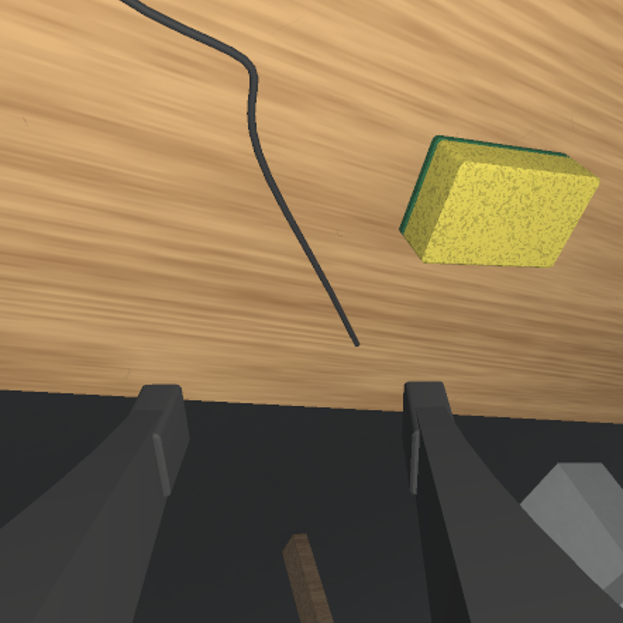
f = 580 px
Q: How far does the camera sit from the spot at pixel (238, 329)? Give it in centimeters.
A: 37.5 cm.
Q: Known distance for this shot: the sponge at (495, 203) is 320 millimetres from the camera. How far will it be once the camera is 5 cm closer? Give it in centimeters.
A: 27 cm.
